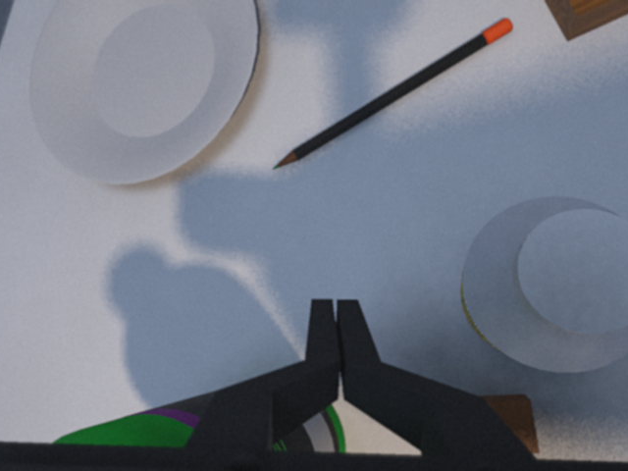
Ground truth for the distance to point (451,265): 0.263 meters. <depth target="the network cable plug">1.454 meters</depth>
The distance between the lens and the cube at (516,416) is 0.226 meters.
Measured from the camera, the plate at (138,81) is 0.326 meters away.
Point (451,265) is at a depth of 0.263 meters.
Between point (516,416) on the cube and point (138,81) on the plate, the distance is 0.283 meters.
